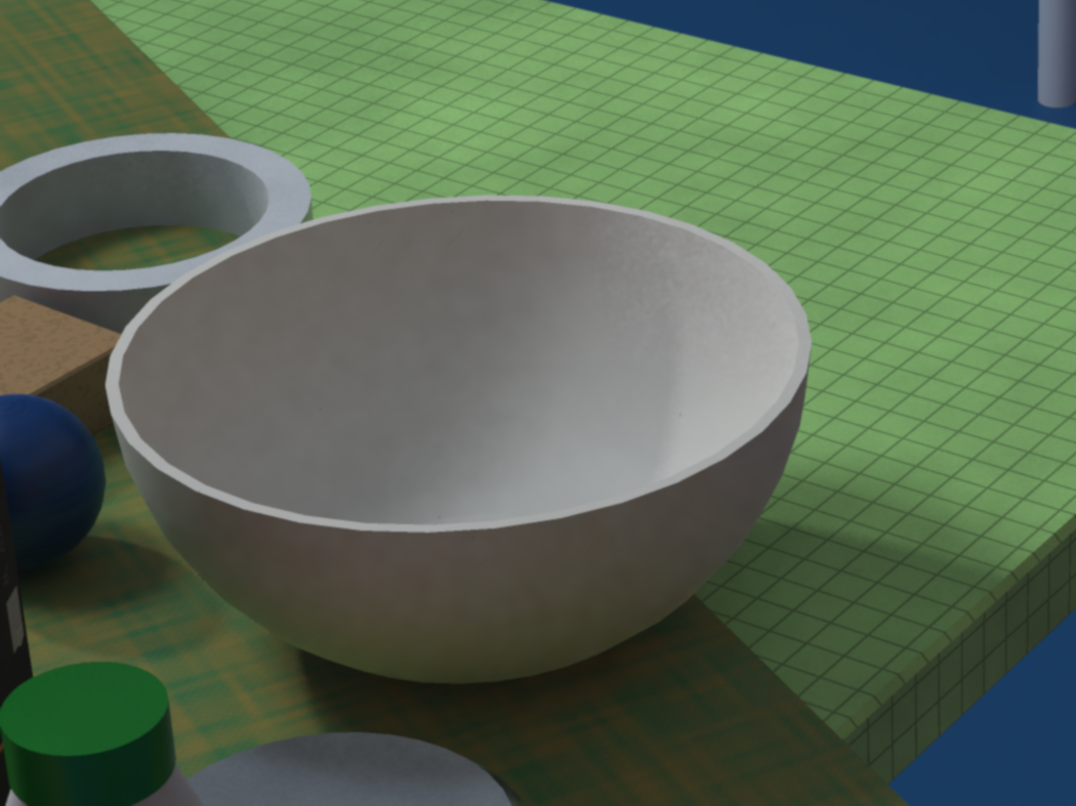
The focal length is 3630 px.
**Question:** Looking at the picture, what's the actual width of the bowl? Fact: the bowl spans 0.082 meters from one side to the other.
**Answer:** 0.082 meters

